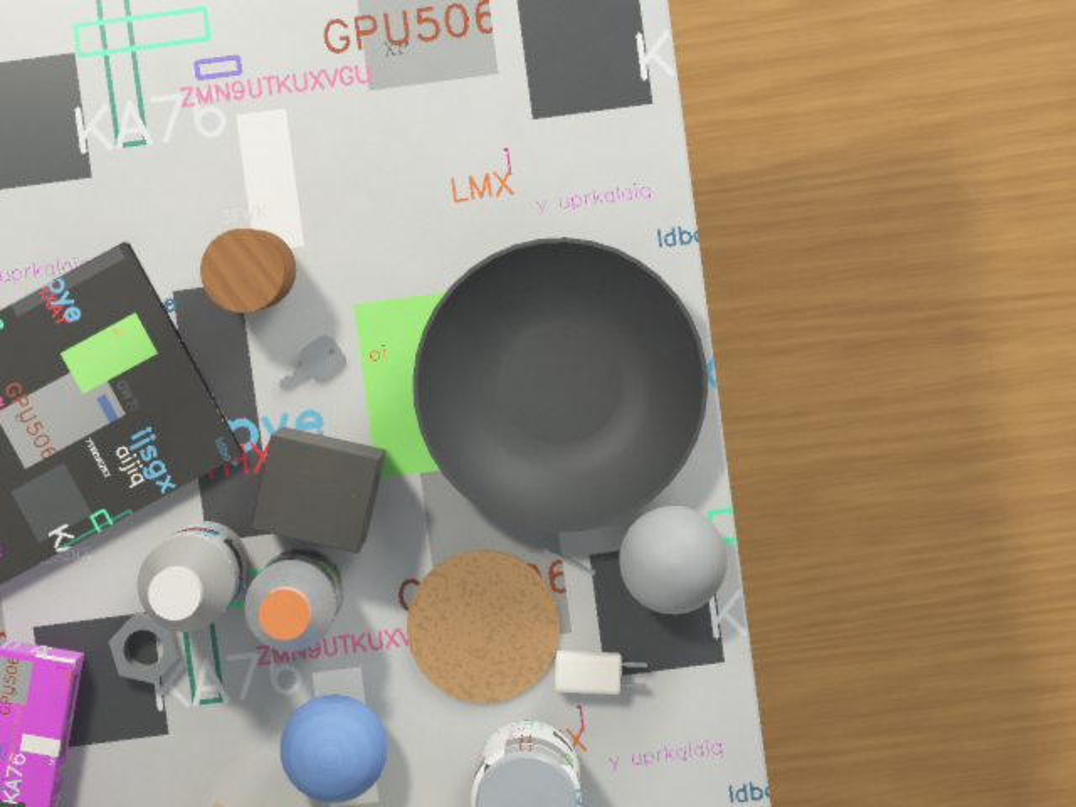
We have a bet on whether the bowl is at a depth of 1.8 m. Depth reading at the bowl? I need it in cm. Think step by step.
True size: about 18.1 cm
Opposite edges: (456, 281), (664, 489)
Apparent size = sqrt((664 - 456)^2 + (489 - 281)^2) = 294 px
Focal length: about 3010 px
Depth = focal length * true size / apparent size = 3010 * 18.1 / 294 = 185.3 cm
